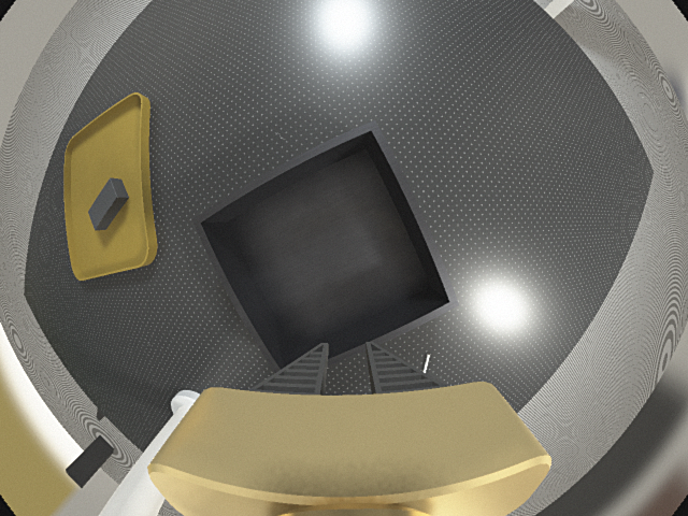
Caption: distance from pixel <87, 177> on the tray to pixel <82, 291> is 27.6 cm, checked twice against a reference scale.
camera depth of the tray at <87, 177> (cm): 36.1
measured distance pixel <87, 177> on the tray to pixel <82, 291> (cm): 27.6
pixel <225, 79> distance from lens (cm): 34.2
